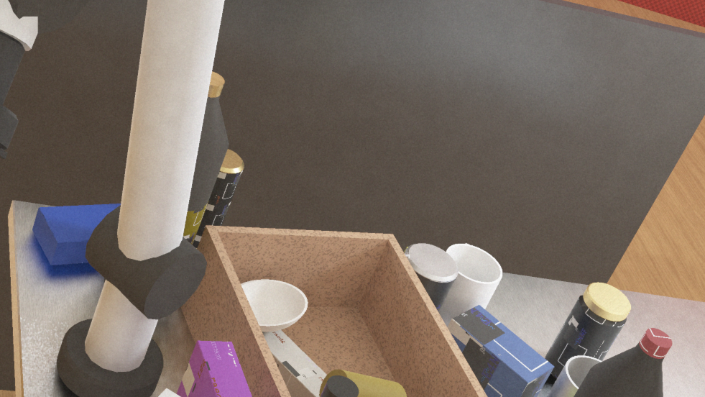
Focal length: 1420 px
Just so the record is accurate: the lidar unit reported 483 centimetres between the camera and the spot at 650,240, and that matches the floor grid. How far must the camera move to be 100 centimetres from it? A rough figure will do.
383 centimetres
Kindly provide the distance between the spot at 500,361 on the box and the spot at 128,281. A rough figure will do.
71 centimetres
